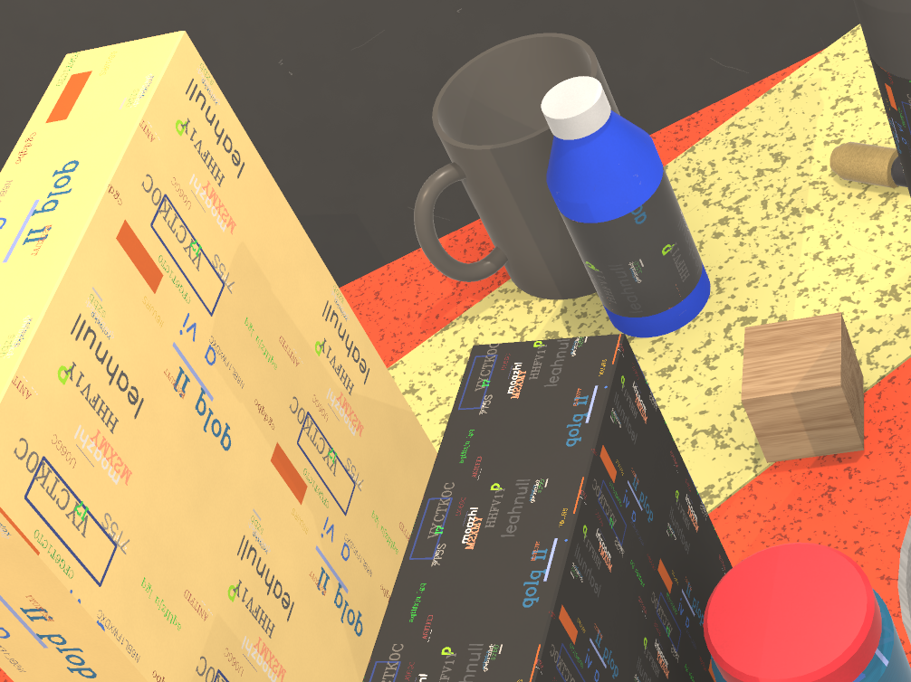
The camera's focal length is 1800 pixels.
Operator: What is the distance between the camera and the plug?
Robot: 912 mm
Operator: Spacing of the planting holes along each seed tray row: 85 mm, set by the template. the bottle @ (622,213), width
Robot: 54 mm
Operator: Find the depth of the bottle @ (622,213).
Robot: 852 mm
